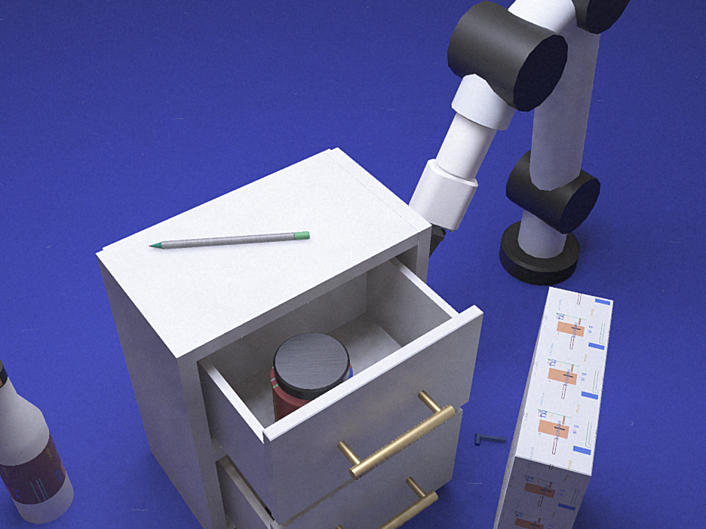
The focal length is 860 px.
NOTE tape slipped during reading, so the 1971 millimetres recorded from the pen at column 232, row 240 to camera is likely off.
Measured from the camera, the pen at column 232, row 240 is 787 millimetres away.
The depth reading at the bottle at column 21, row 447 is 844 millimetres.
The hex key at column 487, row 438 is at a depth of 1014 millimetres.
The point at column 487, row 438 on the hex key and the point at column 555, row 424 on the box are 352 millimetres apart.
